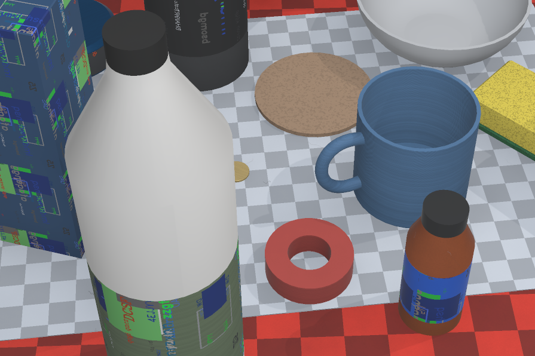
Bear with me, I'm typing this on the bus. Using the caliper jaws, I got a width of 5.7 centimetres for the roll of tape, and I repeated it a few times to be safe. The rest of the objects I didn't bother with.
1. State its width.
5.7 centimetres
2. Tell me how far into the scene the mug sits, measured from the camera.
75.9 centimetres
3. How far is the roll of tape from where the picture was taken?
66.9 centimetres
